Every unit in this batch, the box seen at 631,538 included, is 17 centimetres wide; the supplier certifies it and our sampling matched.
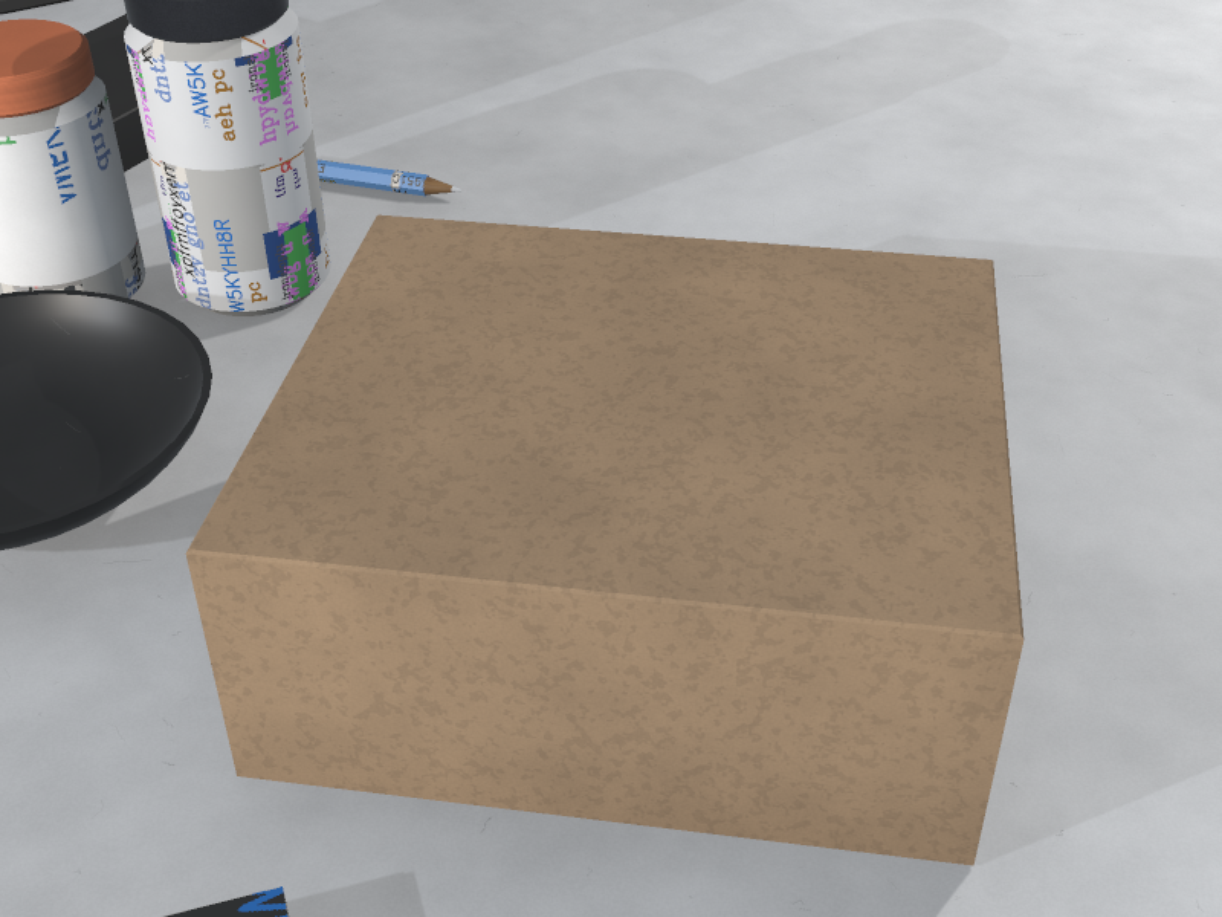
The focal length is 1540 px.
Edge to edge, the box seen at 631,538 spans 17 centimetres.
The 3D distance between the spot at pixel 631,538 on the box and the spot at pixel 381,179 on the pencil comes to 31 centimetres.
